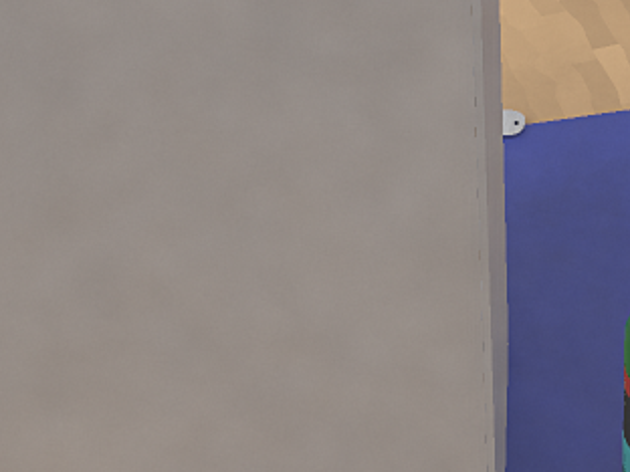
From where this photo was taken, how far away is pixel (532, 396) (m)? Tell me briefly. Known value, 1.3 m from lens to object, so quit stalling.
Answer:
Relative to the camera, pixel (532, 396) sits at a depth of 1.3 m.
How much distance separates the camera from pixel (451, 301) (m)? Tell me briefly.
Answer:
Along the camera's viewing axis, pixel (451, 301) is 1.06 m out.
